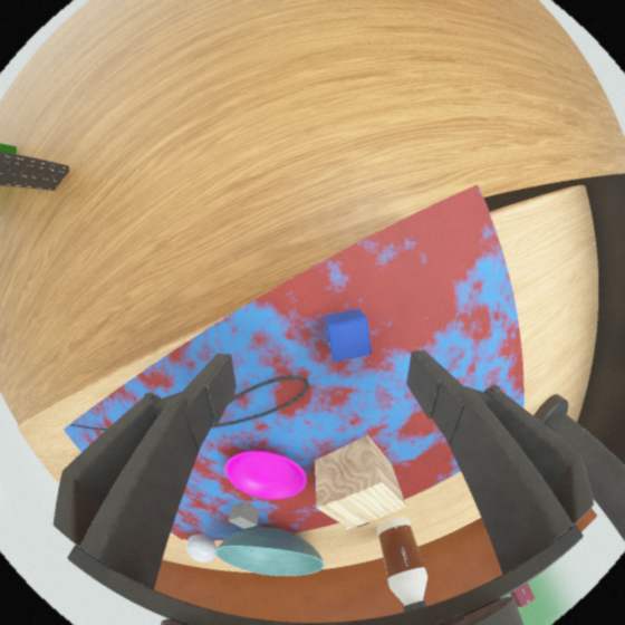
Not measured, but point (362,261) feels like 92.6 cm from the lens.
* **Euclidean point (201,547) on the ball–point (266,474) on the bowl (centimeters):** 25.5
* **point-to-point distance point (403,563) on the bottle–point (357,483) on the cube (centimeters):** 21.4
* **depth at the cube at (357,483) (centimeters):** 16.5
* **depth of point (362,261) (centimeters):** 17.3
